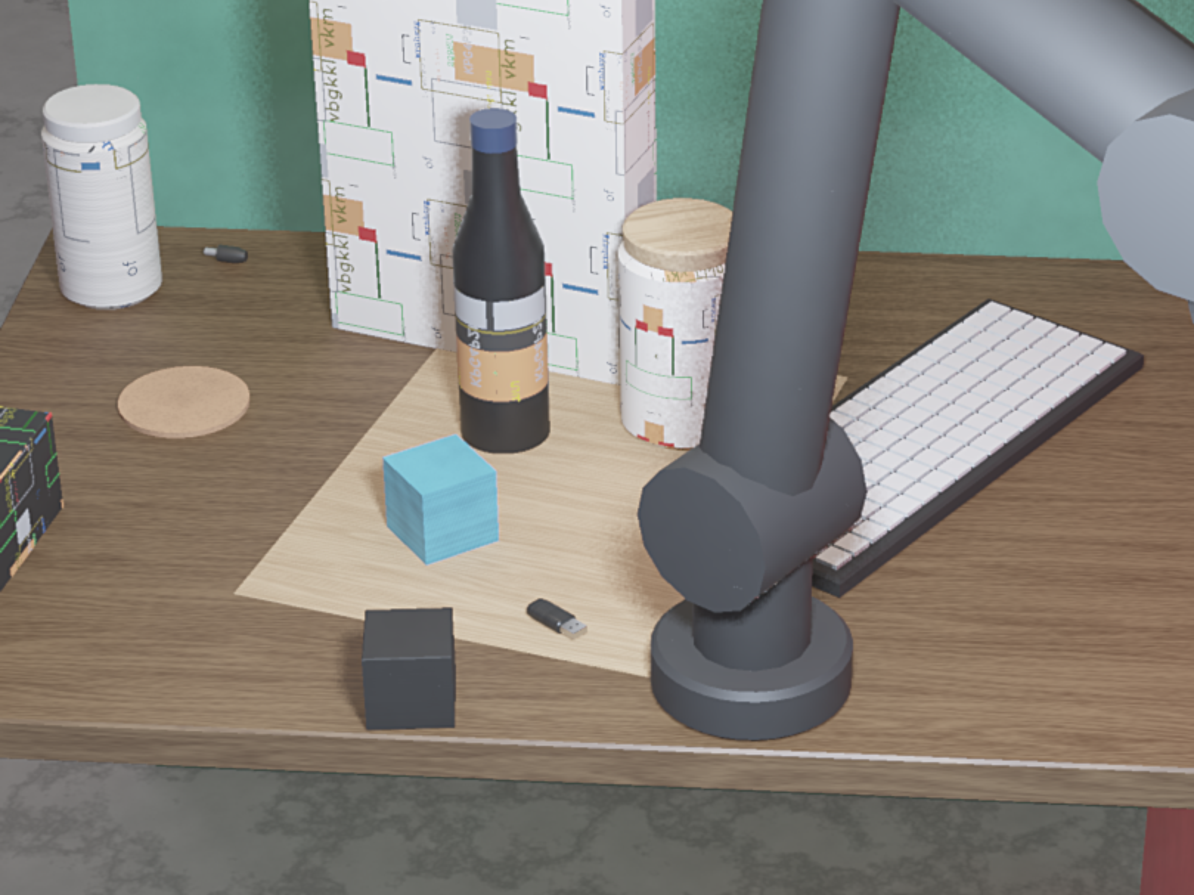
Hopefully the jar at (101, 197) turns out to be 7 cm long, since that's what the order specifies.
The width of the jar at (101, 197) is 7 cm.
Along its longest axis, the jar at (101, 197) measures 16 cm.
